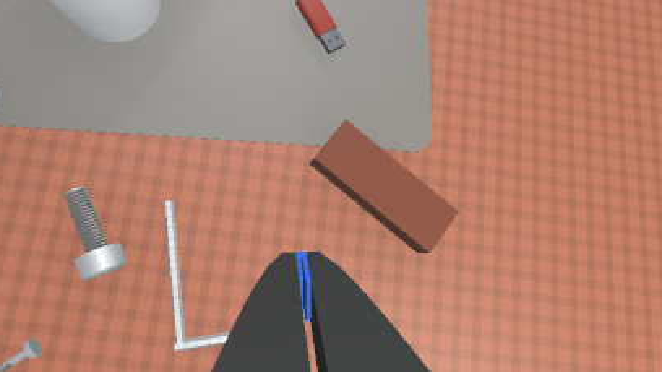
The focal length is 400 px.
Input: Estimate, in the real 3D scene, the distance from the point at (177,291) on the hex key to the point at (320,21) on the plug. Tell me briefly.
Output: Somewhere around 17.9 centimeters.
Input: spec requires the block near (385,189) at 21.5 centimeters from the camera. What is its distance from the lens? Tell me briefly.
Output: 23.1 centimeters.
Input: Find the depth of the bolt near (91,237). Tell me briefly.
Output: About 18.8 centimeters from the camera.
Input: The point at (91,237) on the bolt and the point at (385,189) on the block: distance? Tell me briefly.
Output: Just about 15.7 centimeters.
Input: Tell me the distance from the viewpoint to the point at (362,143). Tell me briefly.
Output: Looks like 23.1 centimeters.
